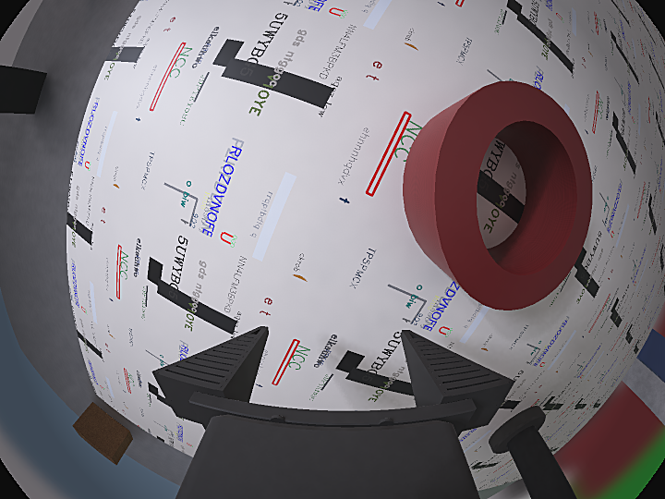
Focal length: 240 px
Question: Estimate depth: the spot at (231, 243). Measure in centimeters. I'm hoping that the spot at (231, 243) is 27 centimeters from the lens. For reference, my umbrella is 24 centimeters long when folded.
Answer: 14.4

